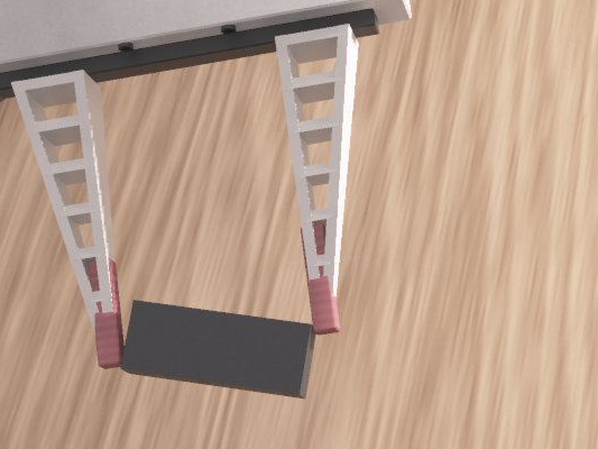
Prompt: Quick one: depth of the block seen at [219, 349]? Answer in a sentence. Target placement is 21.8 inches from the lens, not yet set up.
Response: That's 24.4 inches.

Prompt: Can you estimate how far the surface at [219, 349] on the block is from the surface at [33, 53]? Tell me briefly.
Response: roughly 4.5 inches

